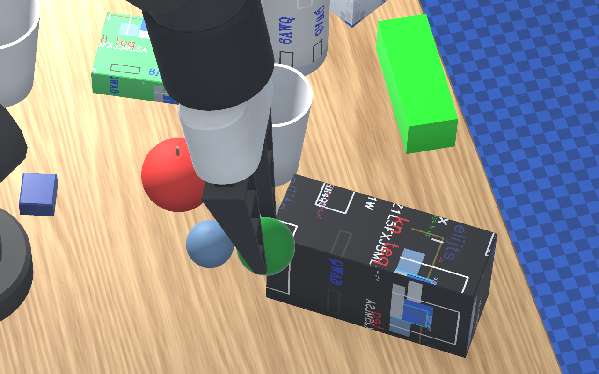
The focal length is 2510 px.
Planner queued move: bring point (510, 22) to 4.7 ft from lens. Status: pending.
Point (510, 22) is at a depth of 11.4 ft.
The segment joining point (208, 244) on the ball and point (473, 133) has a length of 4.4 ft.
